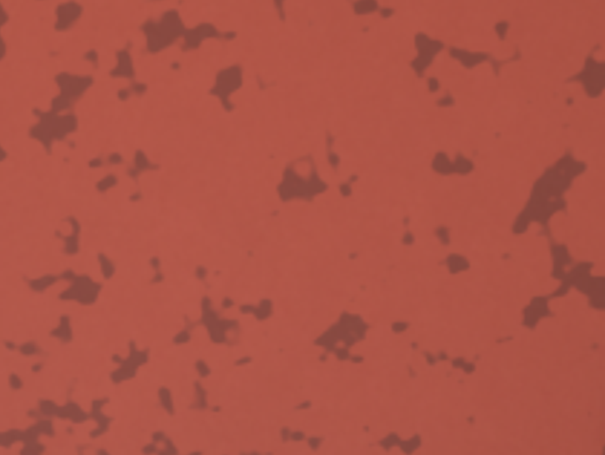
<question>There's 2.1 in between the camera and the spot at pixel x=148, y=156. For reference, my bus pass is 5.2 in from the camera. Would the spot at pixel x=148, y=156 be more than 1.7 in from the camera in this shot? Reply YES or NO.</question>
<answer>YES</answer>
